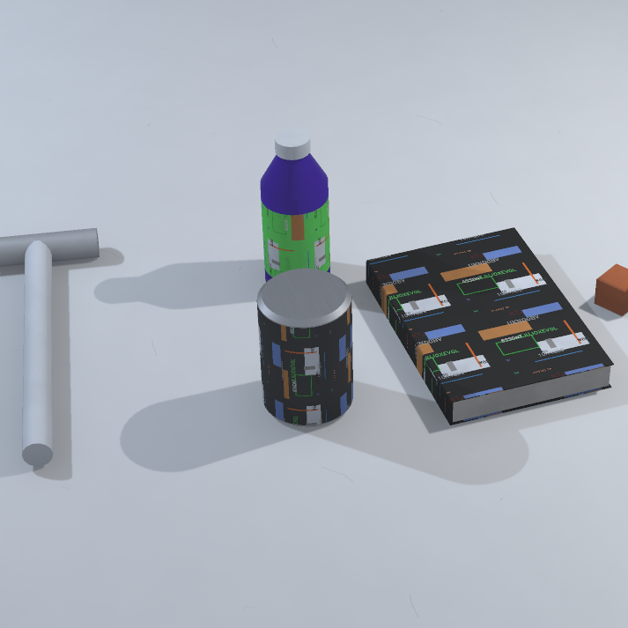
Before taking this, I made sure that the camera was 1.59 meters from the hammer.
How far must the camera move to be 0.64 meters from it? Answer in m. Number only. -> 0.95
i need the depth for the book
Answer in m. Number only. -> 1.53
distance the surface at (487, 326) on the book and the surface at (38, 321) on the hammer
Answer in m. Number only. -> 0.39
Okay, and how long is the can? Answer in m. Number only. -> 0.13
